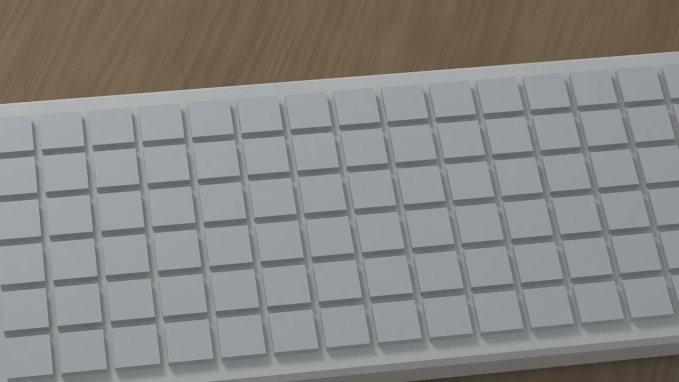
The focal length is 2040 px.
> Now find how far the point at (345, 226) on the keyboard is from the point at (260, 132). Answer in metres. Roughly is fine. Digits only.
0.05
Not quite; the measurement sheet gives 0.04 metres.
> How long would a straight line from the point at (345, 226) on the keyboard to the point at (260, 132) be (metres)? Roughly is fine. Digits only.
0.04
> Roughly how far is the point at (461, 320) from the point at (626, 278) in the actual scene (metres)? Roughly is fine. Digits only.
0.05
